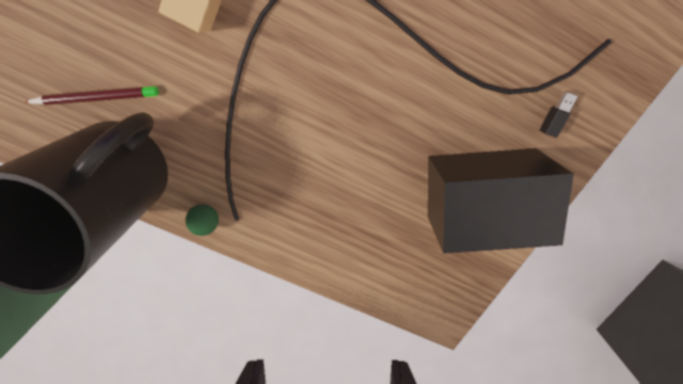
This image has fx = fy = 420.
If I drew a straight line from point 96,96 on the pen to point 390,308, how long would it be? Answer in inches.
11.3
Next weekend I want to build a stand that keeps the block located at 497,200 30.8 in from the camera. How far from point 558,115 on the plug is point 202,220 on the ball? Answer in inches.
10.6
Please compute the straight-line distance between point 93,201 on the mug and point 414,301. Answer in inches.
10.4
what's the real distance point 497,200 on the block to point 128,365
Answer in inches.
62.6
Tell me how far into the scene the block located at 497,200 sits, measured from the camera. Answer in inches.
10.7
